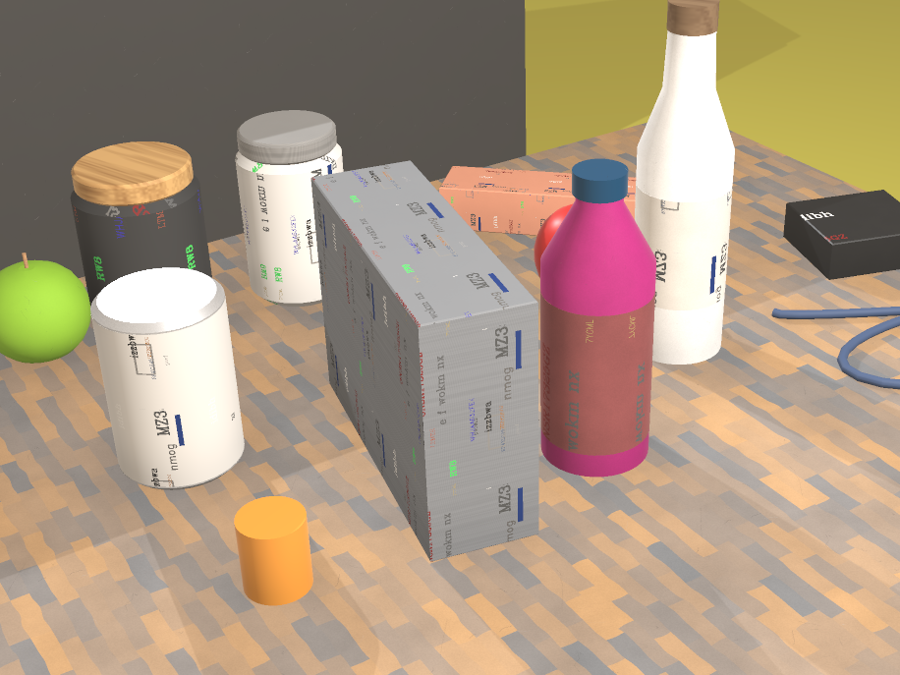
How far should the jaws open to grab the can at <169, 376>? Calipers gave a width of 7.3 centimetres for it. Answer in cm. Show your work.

Real size = 7.3 cm, as given
Answer: 7.3 cm
